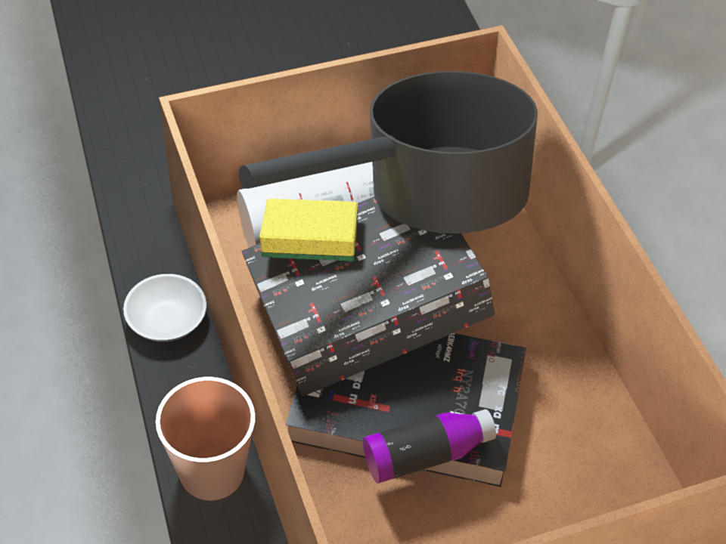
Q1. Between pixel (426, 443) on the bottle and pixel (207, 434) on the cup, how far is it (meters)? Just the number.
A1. 0.224

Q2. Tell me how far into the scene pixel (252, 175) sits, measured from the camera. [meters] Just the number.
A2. 1.091

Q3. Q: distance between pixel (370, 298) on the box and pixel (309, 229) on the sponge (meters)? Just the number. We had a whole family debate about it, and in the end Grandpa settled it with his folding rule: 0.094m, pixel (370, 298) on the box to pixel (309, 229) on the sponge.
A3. 0.094

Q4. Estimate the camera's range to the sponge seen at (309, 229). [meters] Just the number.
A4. 1.226

